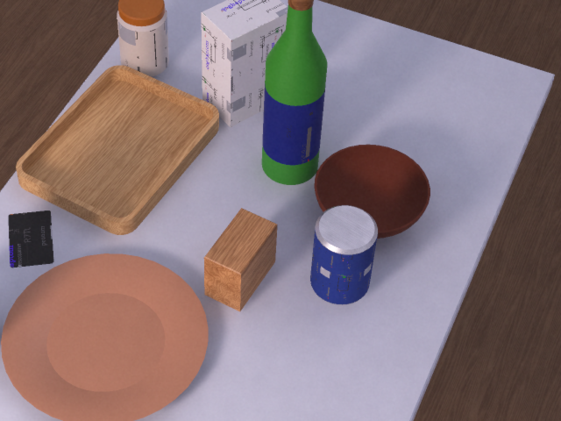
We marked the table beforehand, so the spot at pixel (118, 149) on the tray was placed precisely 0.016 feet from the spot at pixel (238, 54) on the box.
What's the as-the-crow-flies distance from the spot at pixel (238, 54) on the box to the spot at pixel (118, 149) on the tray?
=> That 0.016 feet doesn't fit this picture. I'd estimate 0.7 feet.
